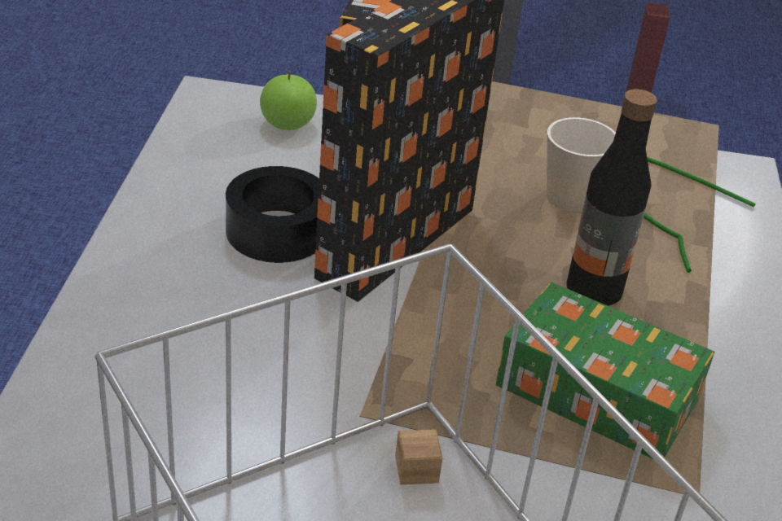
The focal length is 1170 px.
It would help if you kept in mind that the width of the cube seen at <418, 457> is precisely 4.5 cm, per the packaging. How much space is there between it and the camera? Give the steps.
Actual size: about 4.5 cm (your figure)
Endpoints: (396, 458), (441, 456)
Size in pixels = sqrt((441 - 396)^2 + (458 - 456)^2) = 45 px
Depth = focal length * actual size / size in pixels = 1170 * 4.5 / 45 = 117.0 cm
